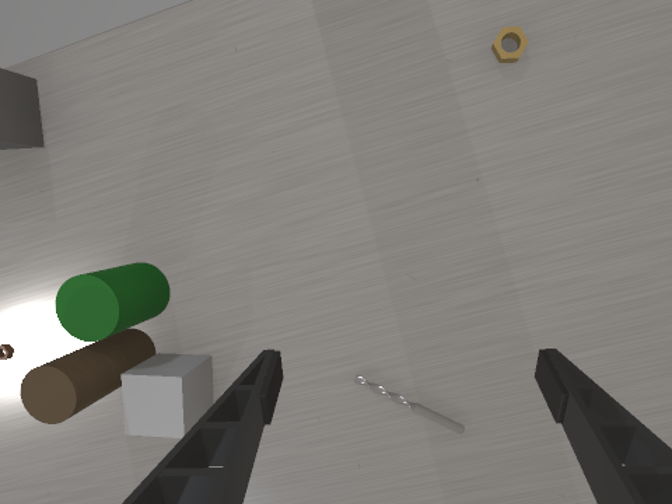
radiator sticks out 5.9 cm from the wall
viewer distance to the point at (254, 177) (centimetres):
28
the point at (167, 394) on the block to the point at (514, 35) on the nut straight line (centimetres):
28
